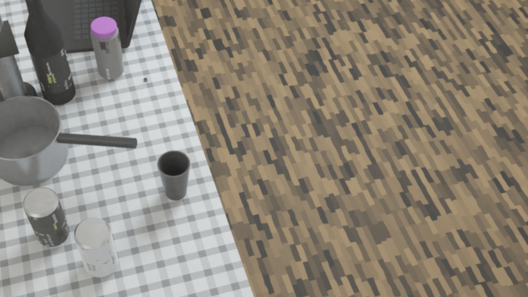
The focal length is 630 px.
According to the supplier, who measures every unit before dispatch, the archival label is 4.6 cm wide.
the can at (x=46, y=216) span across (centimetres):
6.4
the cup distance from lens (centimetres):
130
